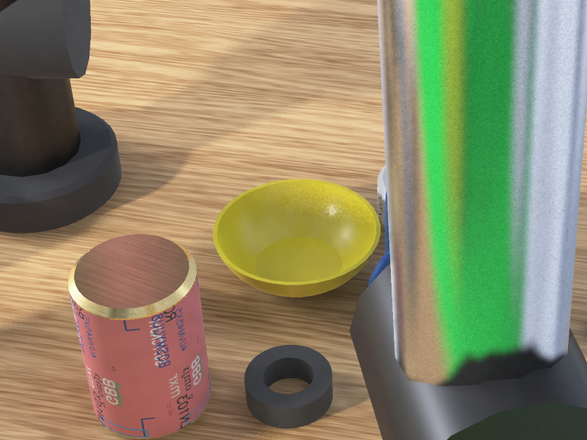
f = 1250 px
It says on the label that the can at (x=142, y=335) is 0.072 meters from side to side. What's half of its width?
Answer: 0.036 meters
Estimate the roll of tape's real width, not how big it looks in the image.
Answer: about 0.055 meters
